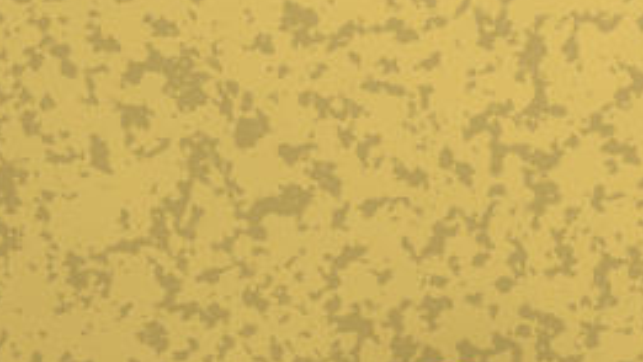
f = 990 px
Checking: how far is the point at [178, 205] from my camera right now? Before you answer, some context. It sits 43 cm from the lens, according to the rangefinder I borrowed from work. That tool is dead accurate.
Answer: The z-distance from the camera to the point at [178, 205] is 43 cm.
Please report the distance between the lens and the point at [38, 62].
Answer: The range from the camera to the point at [38, 62] is 41.7 cm.
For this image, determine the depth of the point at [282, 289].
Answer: Measured from the camera, the point at [282, 289] is 43.8 cm away.
